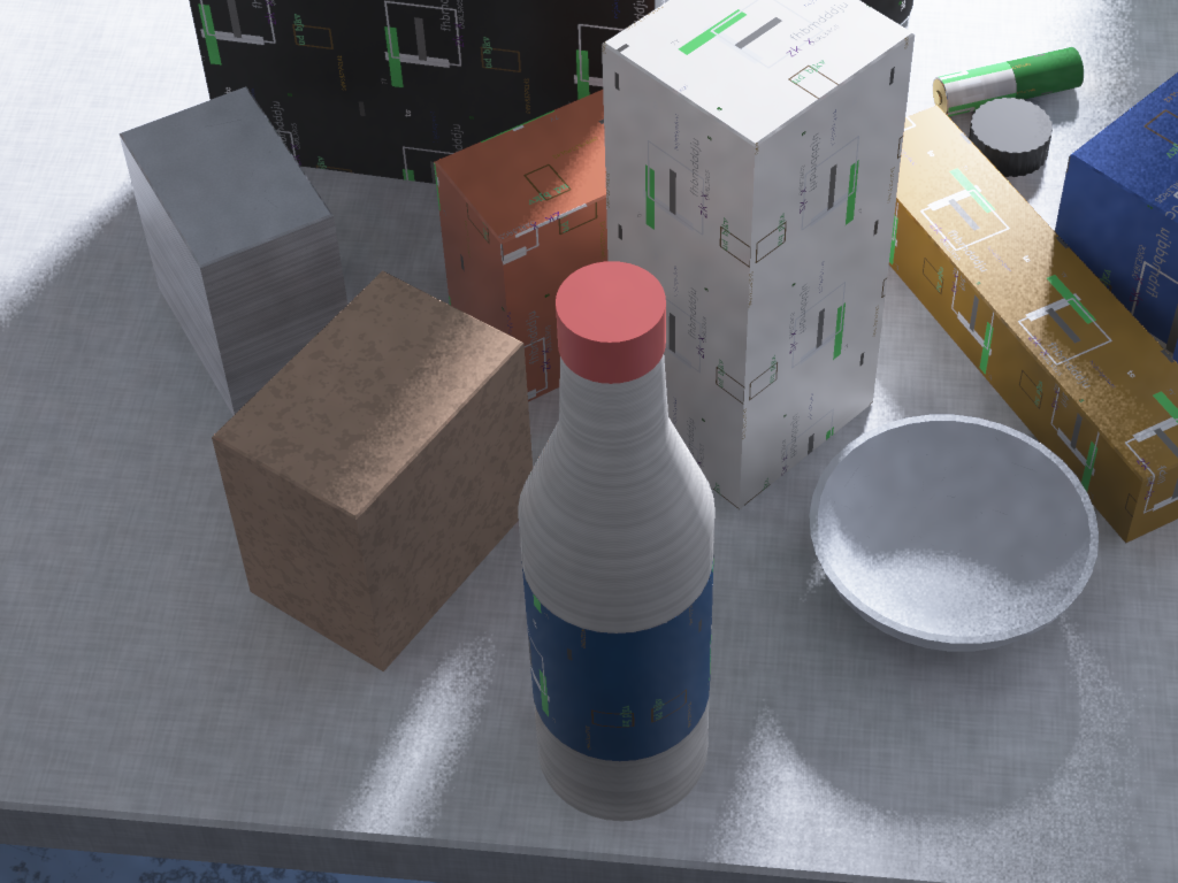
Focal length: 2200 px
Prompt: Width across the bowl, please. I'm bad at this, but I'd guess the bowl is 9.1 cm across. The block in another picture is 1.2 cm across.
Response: 10.3 cm

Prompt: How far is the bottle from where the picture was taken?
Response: 64.7 cm

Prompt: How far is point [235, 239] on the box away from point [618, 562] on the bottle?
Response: 24.6 cm

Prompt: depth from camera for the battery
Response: 96.8 cm

